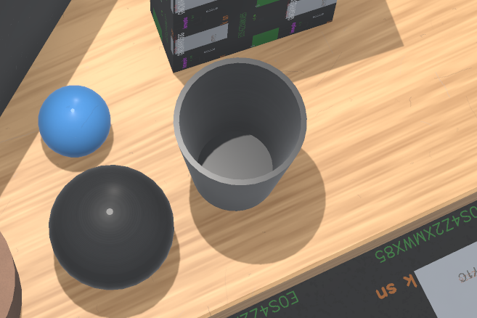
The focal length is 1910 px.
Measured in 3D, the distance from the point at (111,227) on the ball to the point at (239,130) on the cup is 11.5 cm.
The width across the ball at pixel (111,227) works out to 6.5 cm.
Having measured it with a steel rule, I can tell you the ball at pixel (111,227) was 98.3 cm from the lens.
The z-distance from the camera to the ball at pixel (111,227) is 98.3 cm.
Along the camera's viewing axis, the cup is 106.6 cm out.
